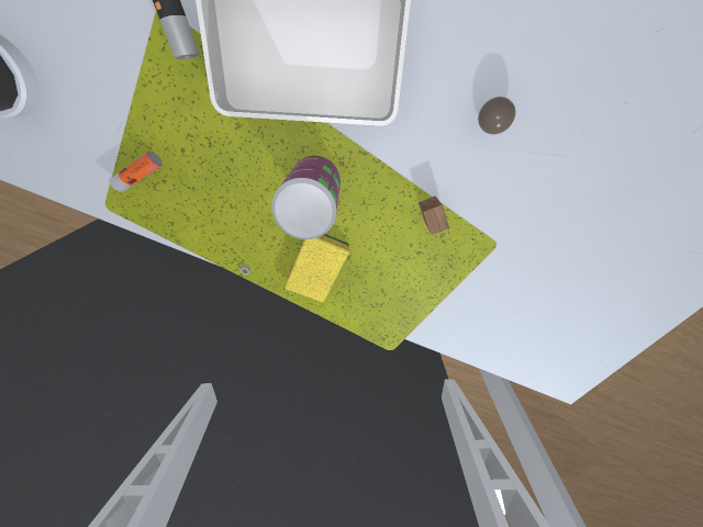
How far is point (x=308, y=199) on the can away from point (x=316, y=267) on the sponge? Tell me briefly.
Around 16.5 cm.
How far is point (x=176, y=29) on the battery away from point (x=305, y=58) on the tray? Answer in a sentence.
My estimate is 13.2 cm.
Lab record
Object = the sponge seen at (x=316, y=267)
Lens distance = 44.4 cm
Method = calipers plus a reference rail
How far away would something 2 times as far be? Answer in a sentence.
That would be 88.8 cm.
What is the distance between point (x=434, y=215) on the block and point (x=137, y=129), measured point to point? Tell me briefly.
38.4 cm
